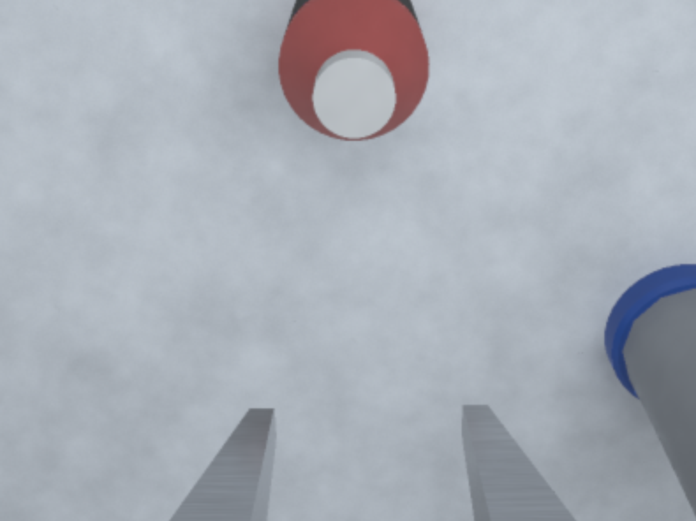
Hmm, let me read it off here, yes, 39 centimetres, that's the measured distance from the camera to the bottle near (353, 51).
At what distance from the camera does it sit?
39 centimetres
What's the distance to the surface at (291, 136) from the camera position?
58 centimetres
